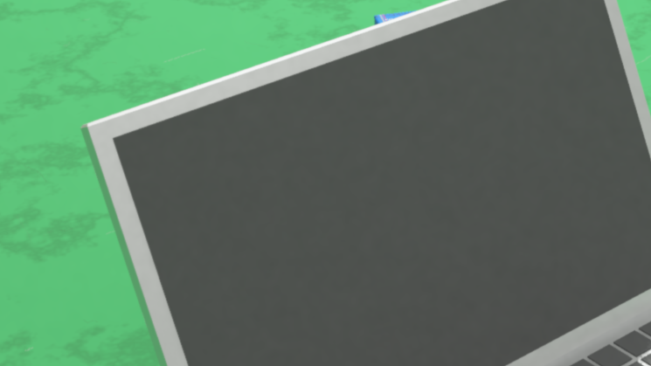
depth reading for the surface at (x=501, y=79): 73.8 centimetres.
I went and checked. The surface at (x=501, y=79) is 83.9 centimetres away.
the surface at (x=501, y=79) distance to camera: 83.9 centimetres.
